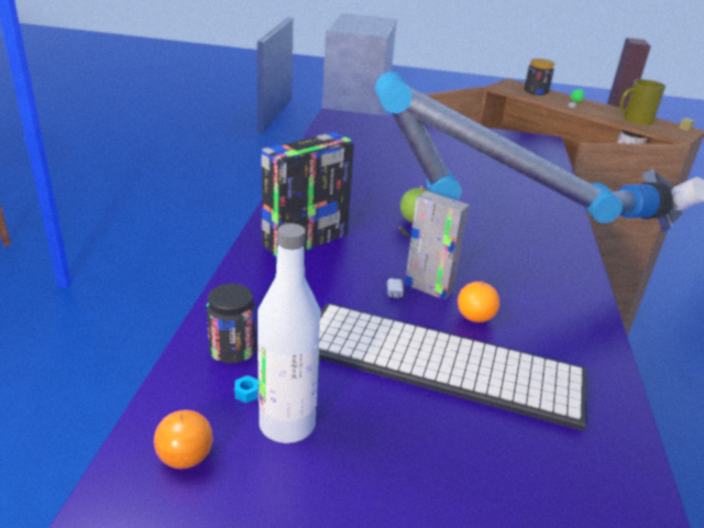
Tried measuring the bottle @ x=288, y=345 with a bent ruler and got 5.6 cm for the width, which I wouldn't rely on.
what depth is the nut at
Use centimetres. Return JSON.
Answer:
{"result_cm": 89.6}
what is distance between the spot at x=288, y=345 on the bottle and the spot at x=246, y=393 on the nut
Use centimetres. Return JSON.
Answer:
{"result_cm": 17.5}
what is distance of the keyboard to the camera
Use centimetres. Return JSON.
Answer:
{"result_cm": 97.6}
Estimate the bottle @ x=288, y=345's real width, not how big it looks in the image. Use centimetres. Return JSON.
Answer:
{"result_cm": 7.3}
